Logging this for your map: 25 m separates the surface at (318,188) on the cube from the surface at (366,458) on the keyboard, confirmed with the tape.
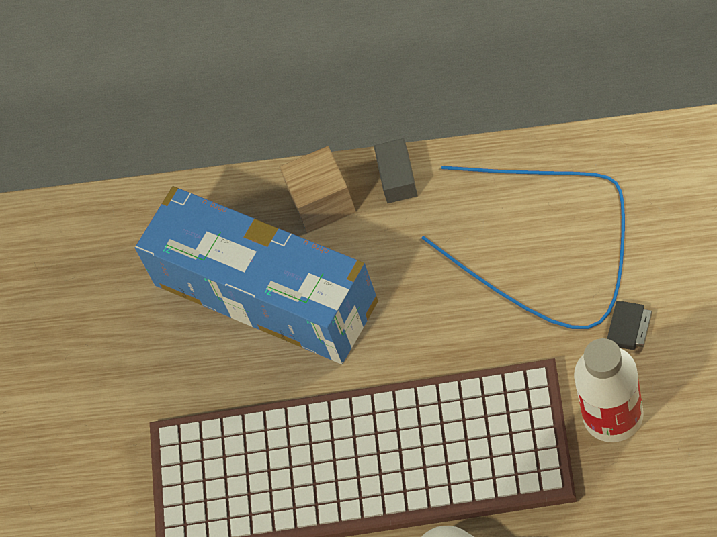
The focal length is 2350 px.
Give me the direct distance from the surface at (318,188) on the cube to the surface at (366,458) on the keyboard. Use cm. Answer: That 25 m doesn't fit this picture. I'd estimate 25 centimetres.
